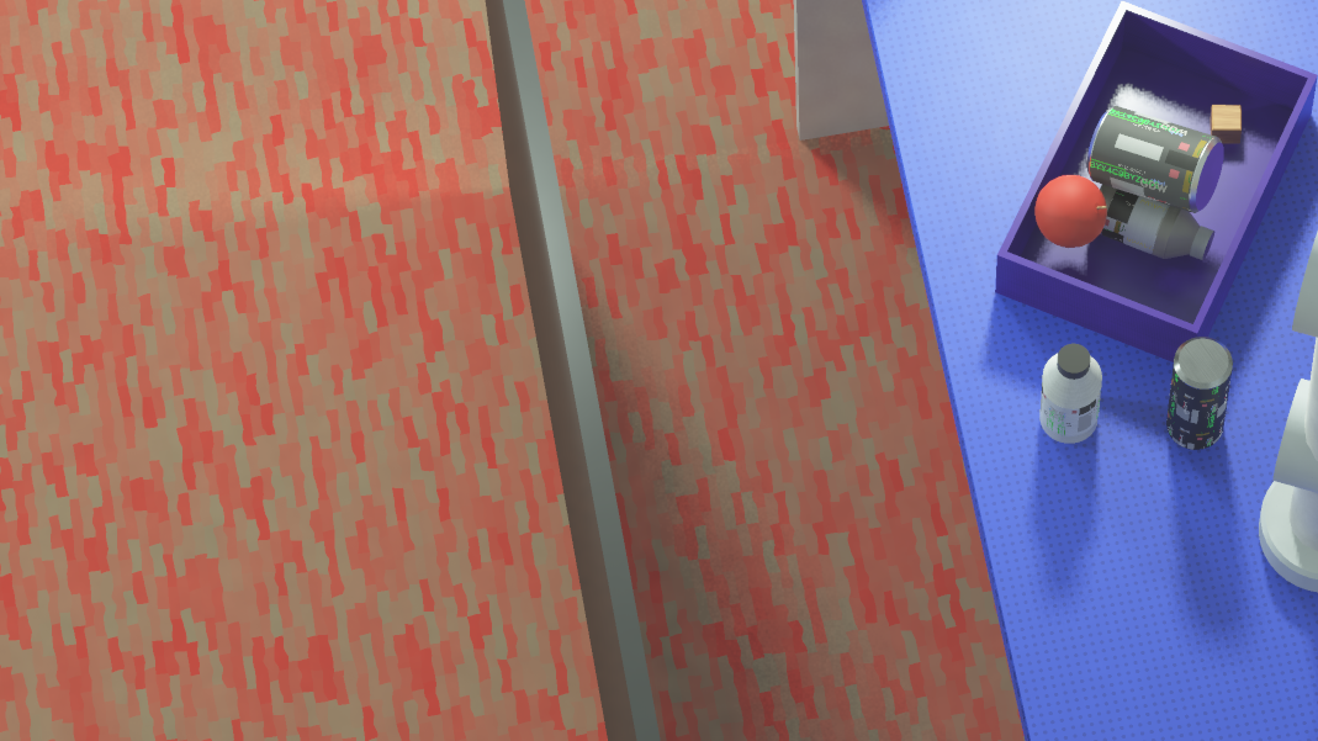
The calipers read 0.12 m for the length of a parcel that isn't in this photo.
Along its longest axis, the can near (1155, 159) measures 0.12 m.
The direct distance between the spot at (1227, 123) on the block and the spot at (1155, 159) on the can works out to 0.15 m.
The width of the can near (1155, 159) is 0.07 m.
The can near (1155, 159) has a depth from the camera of 4.6 m.
